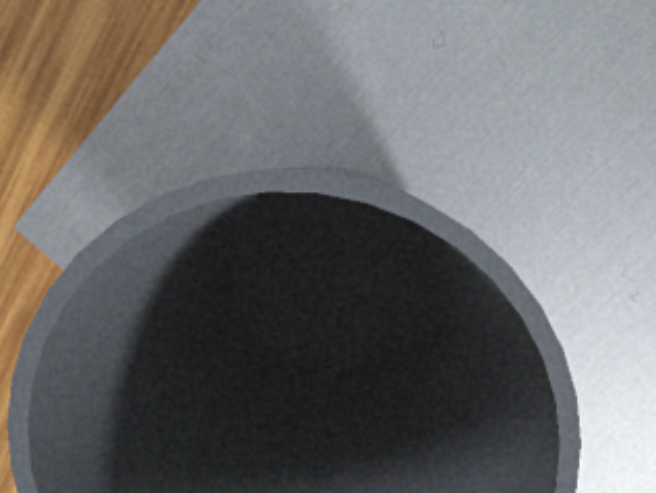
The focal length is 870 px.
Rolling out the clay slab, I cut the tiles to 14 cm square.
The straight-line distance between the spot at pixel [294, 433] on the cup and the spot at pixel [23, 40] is 12.2 cm.
